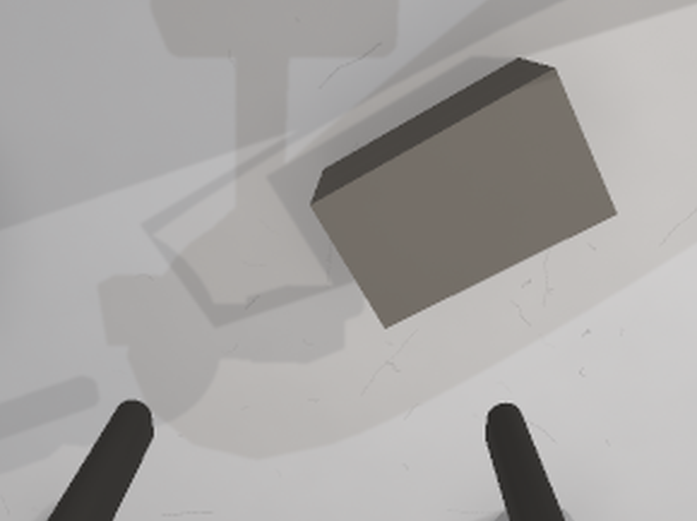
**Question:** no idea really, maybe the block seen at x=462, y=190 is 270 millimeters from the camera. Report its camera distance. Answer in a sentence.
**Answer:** Seen from the camera, the block seen at x=462, y=190 lies at a depth of 213 millimeters.

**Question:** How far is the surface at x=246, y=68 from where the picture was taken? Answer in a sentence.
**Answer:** The surface at x=246, y=68 has a depth from the camera of 259 millimeters.

